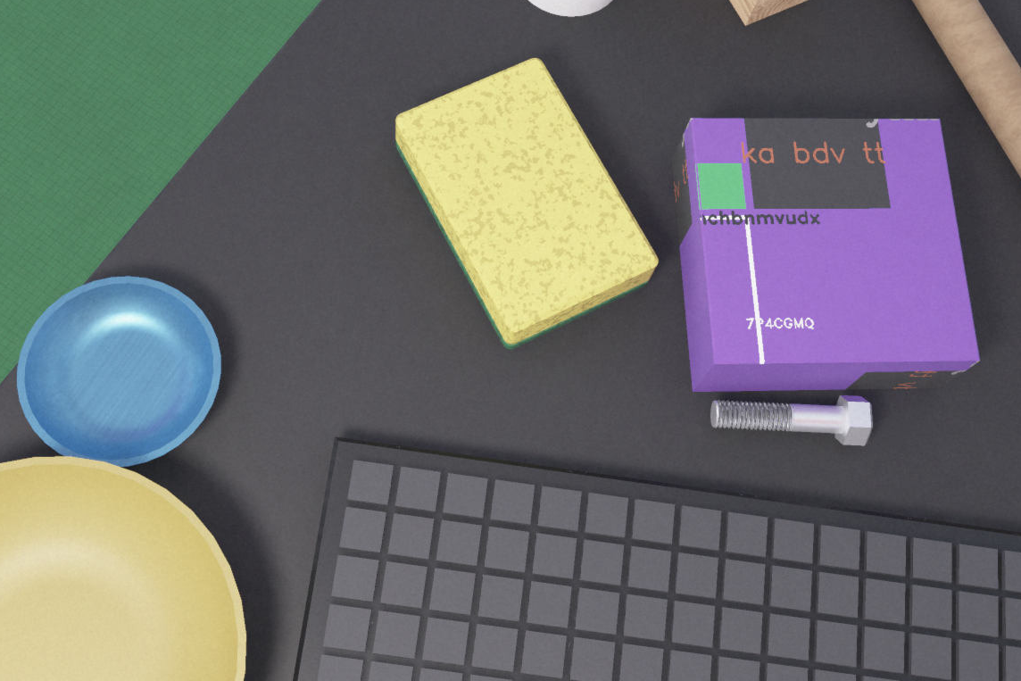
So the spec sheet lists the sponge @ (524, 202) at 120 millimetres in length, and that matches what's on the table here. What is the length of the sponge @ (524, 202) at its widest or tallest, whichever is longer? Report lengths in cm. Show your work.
Physical size = 12.0 cm (given)
No estimate is needed, so the answer is 12.0 cm.
